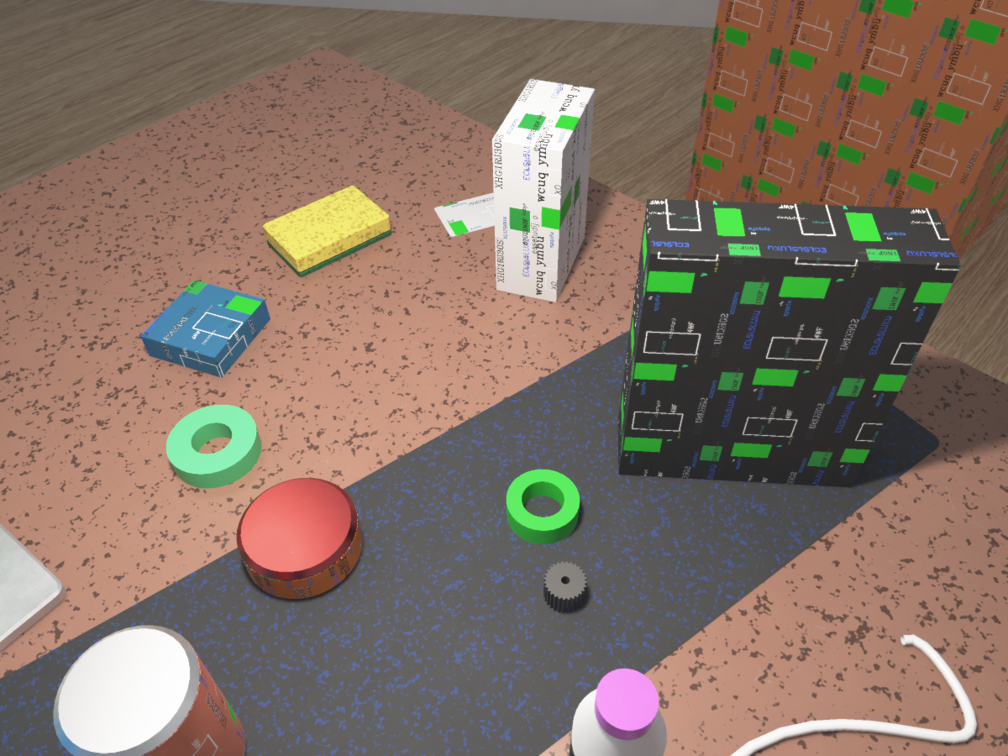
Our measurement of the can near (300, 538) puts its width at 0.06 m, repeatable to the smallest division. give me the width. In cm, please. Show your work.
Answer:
Real span: about 6.0 cm (your figure)
There's nothing to calculate: the width is 6.0 cm.
